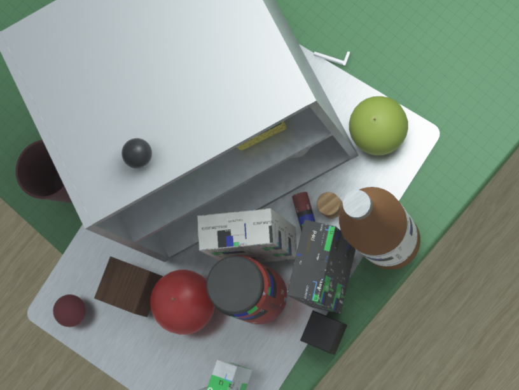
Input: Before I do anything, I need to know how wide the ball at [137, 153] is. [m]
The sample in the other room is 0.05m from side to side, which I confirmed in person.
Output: 0.03m
